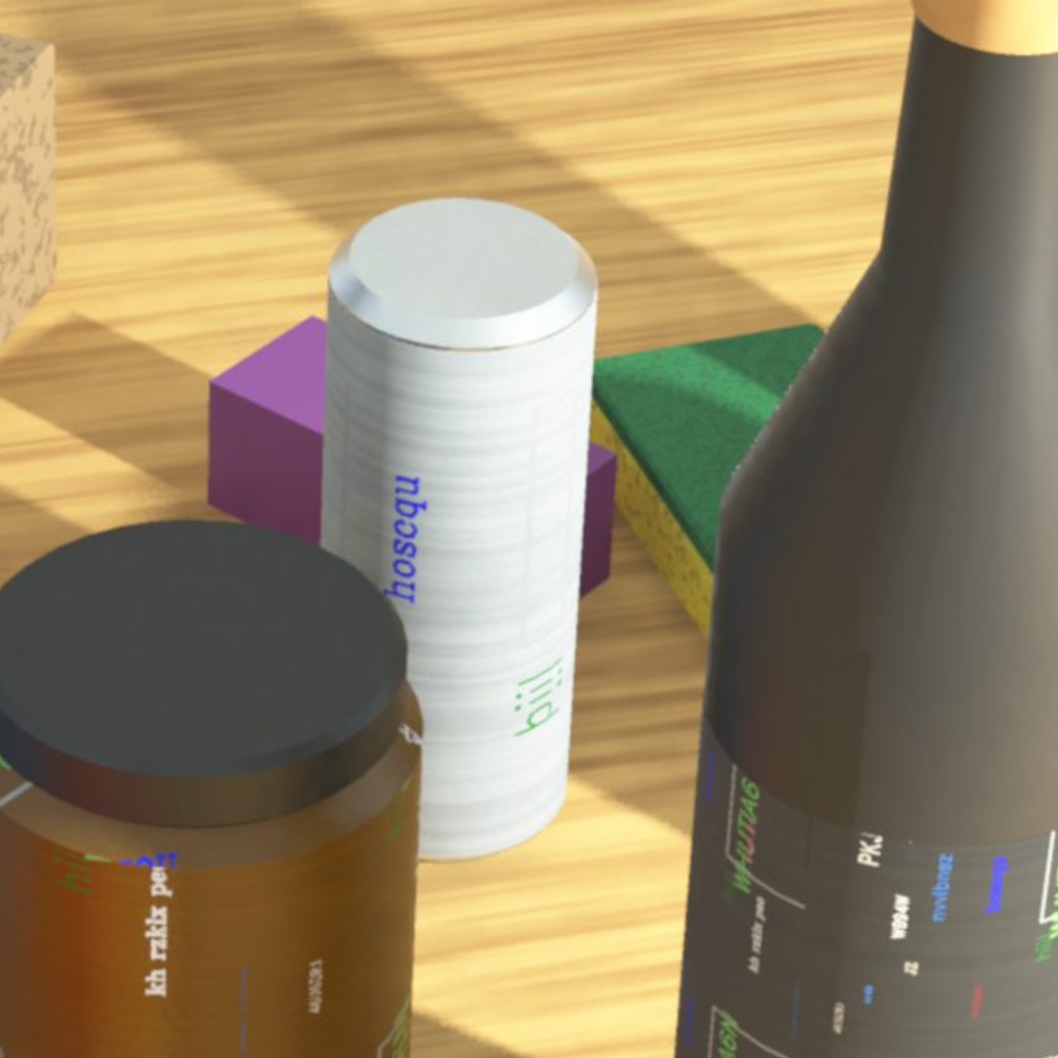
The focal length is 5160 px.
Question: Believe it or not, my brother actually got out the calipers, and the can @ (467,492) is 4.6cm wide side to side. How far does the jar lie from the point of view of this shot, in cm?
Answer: 81.3cm

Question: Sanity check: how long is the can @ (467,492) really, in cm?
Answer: 12.3cm

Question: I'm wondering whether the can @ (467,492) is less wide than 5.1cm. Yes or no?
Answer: yes

